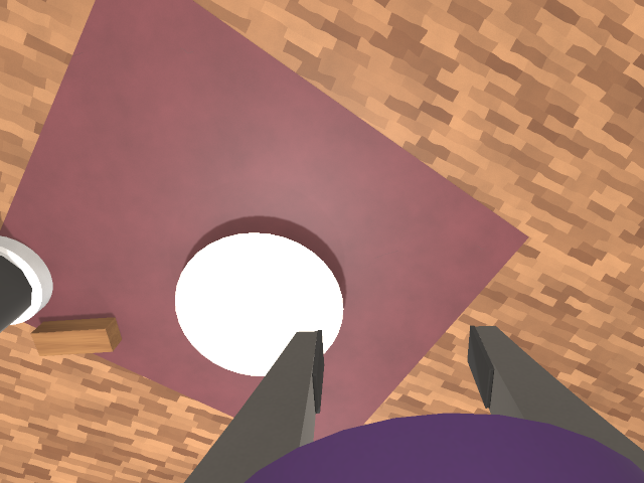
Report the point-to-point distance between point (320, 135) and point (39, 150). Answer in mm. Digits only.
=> 249
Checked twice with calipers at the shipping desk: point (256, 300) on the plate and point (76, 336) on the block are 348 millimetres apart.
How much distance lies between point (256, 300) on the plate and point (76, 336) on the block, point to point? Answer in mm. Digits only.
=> 348
